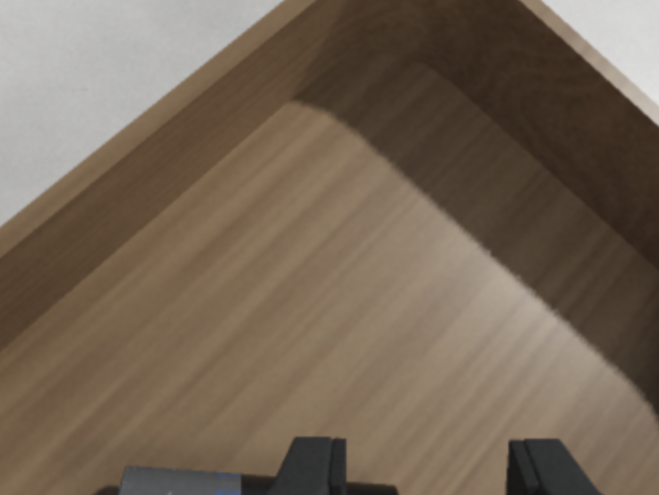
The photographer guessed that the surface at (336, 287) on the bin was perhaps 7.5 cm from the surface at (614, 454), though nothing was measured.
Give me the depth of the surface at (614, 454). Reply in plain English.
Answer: About 23.3 cm.
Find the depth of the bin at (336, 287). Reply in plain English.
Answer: Somewhere near 23.7 cm.
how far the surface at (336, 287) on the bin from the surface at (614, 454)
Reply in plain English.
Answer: It comes to 10 cm.
